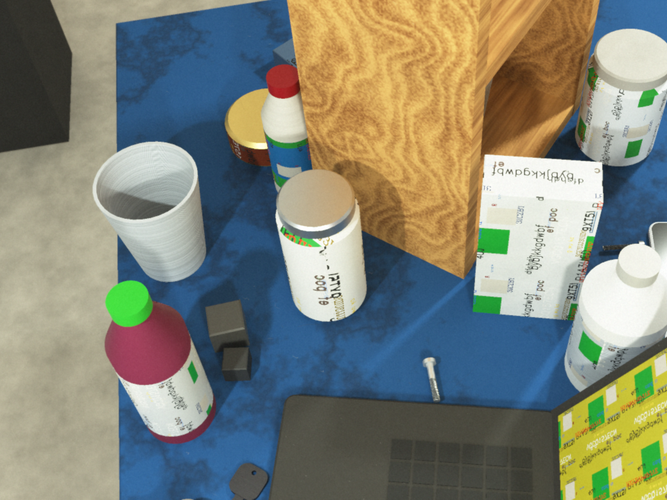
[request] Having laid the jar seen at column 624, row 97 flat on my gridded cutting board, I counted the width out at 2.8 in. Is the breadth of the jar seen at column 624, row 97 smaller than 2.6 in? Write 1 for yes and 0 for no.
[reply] 0
